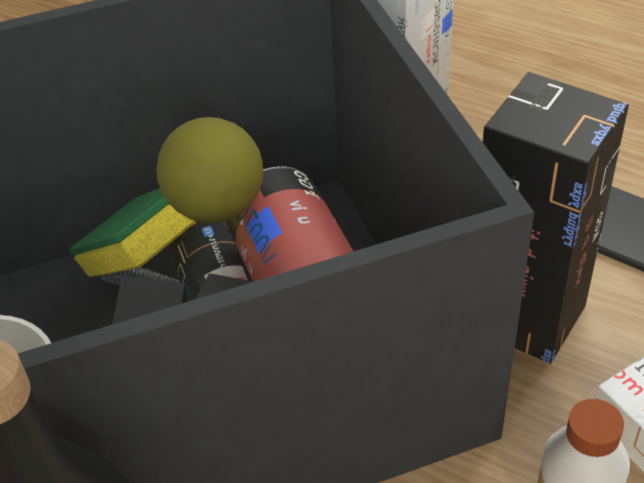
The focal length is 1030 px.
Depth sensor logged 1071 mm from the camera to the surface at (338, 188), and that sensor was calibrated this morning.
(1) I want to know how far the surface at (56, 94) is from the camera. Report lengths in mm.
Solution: Approx. 893 mm.
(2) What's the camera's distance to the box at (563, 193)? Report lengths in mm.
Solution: Approx. 765 mm.
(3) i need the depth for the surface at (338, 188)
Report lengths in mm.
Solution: 1071 mm.
